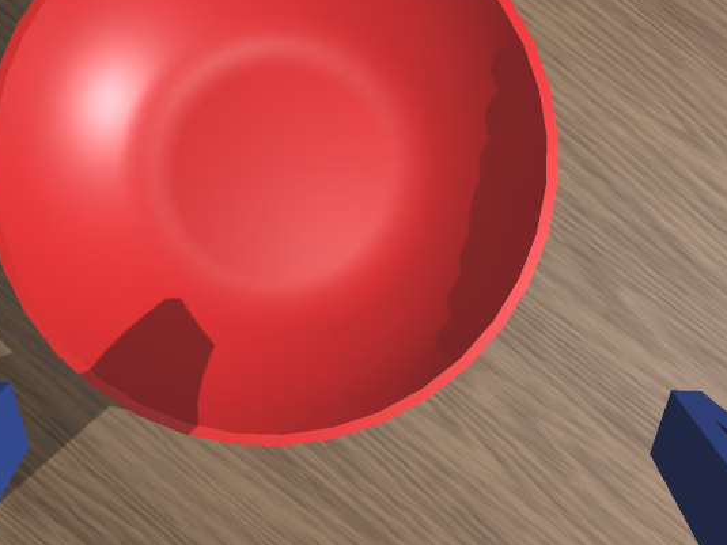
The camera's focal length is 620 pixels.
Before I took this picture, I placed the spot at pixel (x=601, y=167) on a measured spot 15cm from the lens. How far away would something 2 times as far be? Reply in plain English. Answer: Going by the figure you gave, it's 30cm.
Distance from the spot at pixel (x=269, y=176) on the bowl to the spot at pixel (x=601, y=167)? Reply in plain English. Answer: A straight line from the spot at pixel (x=269, y=176) on the bowl to the spot at pixel (x=601, y=167) would be 7.9cm long.
